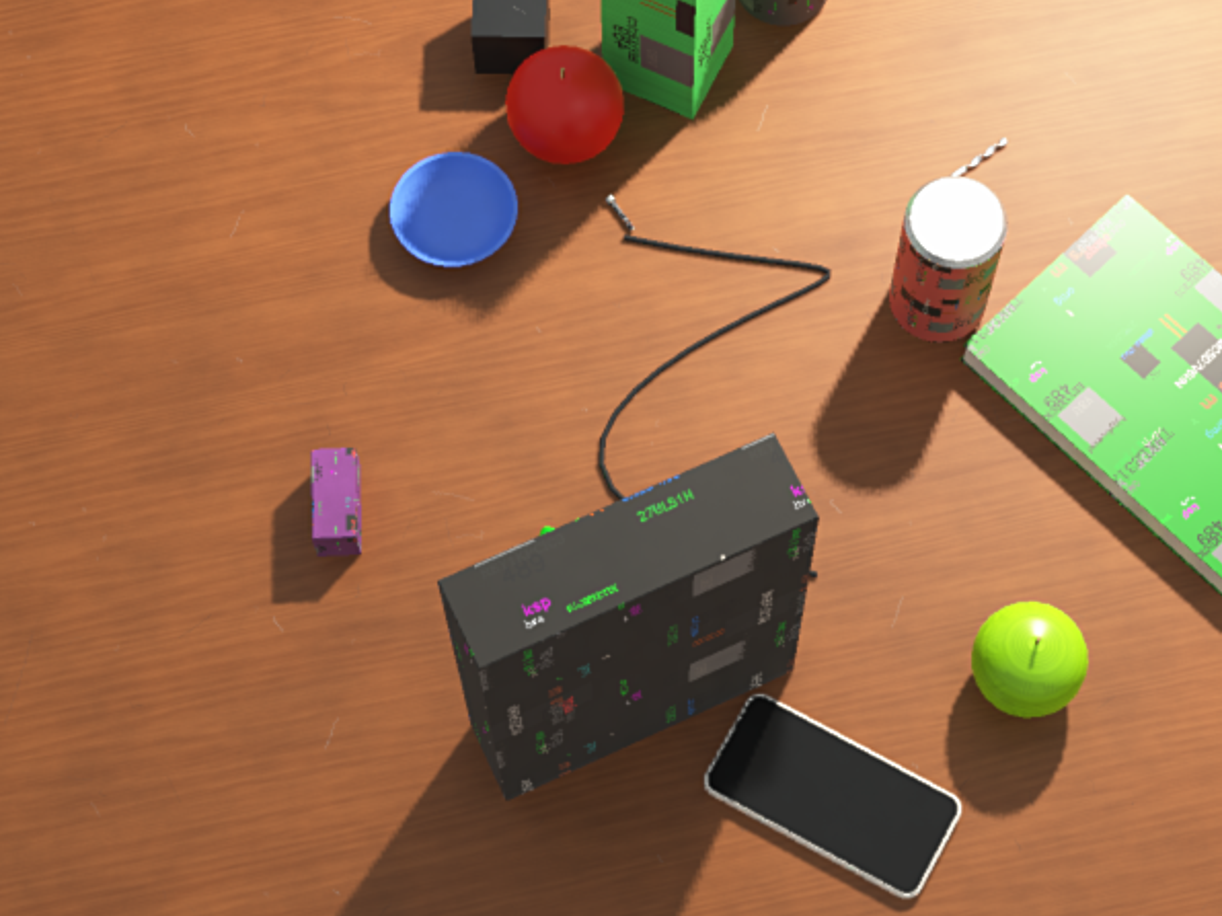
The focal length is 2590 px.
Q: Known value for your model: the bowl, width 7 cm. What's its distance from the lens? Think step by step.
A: True size = 7.0 cm (given)
Edge pixels: (391, 209), (516, 209)
Size in the image = 516 − 391 = 125 px
Distance from the camera = focal length × true size ÷ size in the image = 2590 × 7.0 ÷ 125 = 145.0 cm
